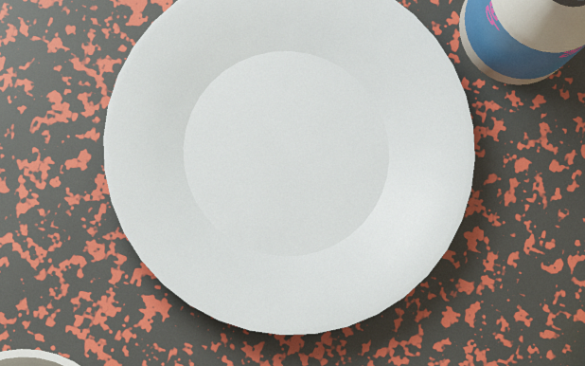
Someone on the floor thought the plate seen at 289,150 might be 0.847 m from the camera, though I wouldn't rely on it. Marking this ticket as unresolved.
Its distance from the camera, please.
1.154 m
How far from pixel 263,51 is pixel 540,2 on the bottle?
0.148 m
